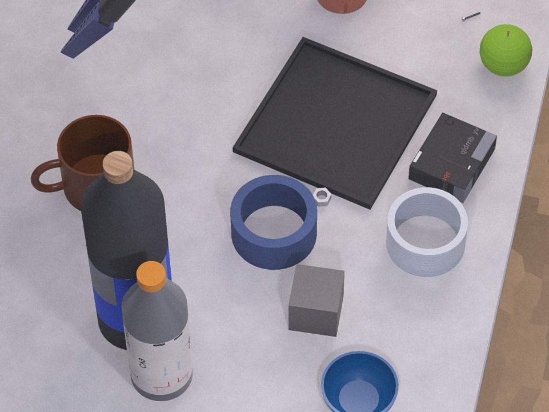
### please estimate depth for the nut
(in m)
2.5 m

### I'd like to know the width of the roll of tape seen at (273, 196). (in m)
0.1 m

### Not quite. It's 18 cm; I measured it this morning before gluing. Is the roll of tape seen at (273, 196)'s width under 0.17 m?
no

